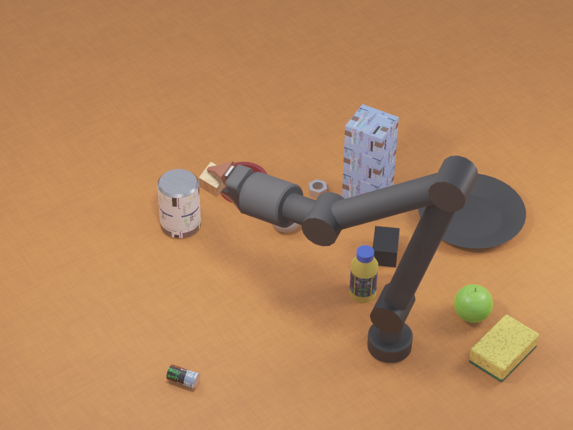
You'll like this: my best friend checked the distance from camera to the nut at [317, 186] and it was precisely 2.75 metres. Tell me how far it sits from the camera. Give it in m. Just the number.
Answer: 2.75
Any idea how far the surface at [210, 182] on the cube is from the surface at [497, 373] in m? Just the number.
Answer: 0.57
